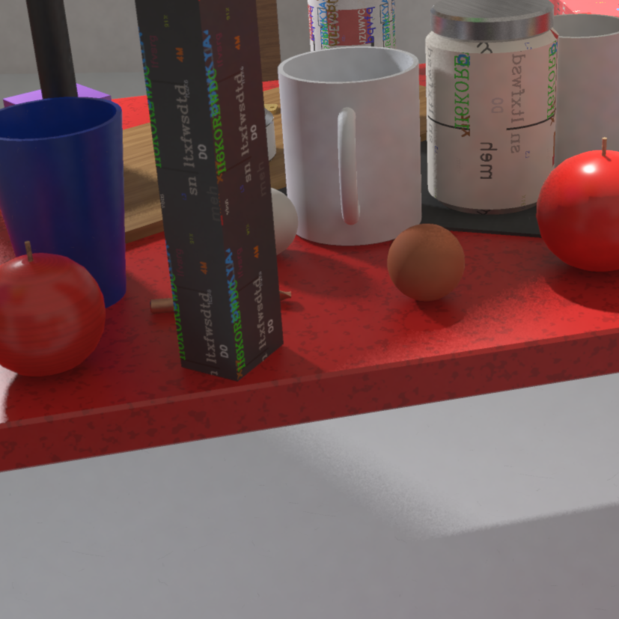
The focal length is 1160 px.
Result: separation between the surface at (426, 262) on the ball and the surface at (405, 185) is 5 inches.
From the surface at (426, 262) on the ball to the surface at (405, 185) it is 5 inches.
